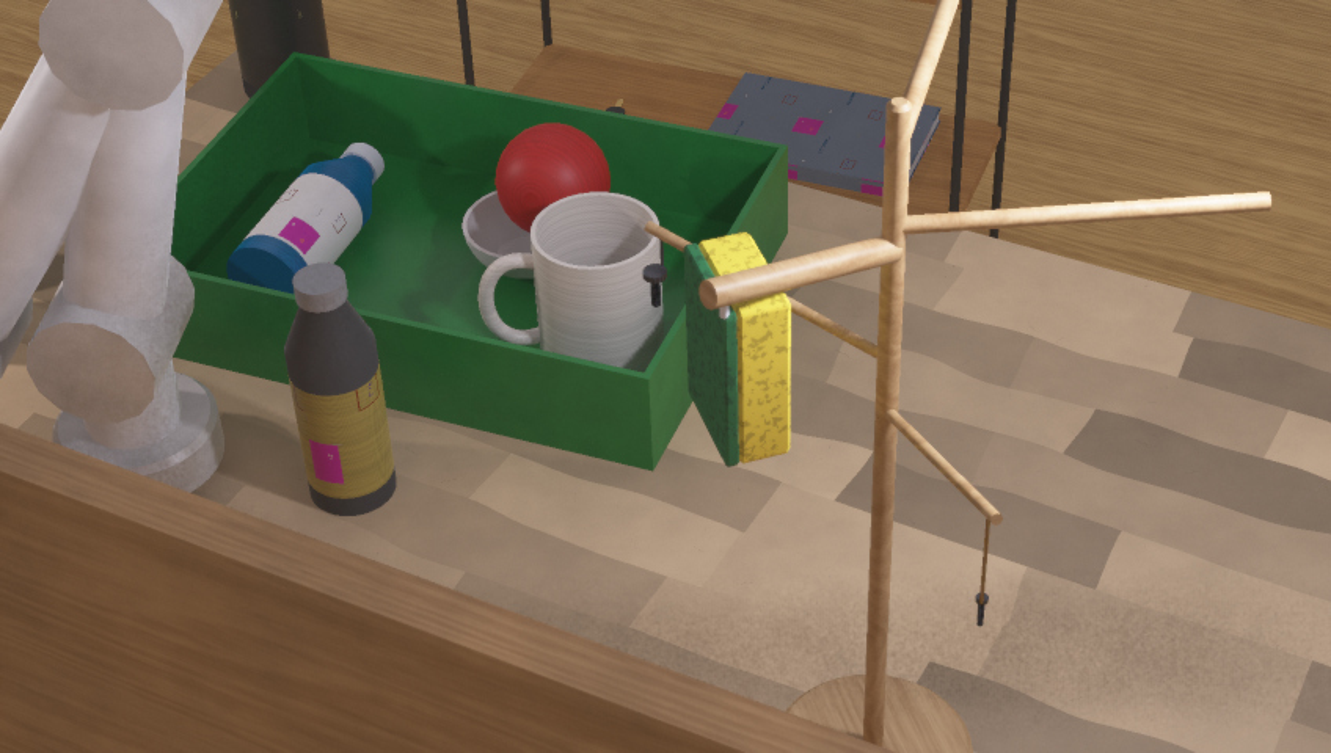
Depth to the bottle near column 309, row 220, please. Around 152.3cm
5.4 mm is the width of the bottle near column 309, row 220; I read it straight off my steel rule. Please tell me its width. I think there's been a mix-up: it looks like 5.4cm, not 5.4 mm.
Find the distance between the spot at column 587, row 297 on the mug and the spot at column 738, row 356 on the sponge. Around 43.8cm
